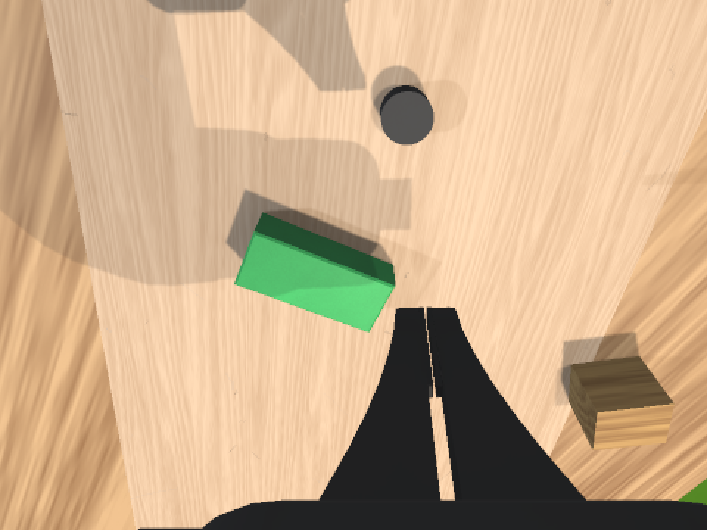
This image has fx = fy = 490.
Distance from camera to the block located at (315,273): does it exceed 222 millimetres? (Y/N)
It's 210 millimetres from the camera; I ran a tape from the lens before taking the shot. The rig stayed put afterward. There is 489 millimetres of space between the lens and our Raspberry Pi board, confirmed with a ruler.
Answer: N
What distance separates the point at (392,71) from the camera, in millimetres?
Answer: 189
